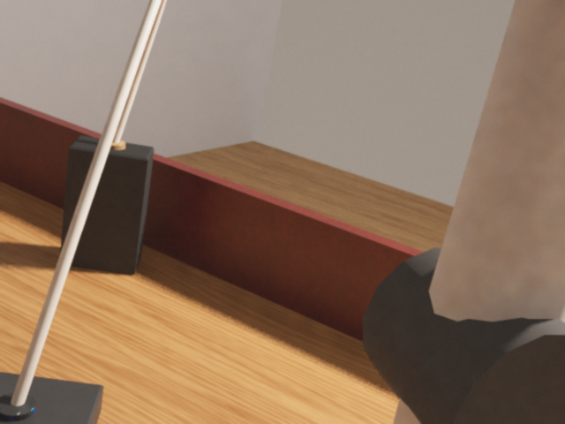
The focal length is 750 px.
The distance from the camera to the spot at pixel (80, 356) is 679 millimetres.
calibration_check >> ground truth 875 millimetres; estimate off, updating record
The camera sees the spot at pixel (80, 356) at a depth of 875 millimetres.
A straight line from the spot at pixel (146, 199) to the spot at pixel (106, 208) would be 63 millimetres long.
